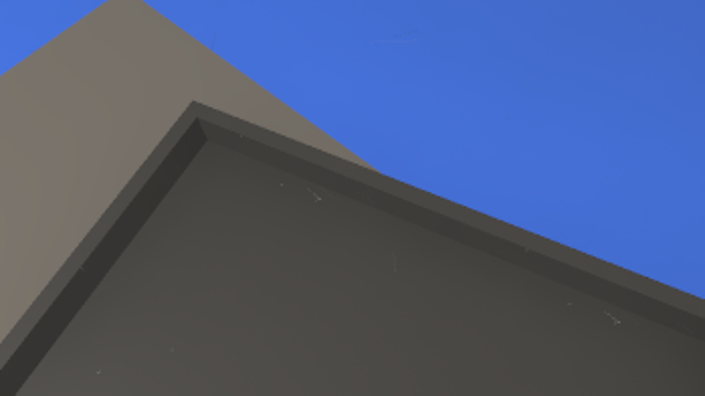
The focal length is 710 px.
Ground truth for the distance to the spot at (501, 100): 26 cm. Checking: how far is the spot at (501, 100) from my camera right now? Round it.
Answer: 26 cm
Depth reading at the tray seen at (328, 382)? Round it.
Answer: 21 cm
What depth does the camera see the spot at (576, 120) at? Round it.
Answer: 25 cm
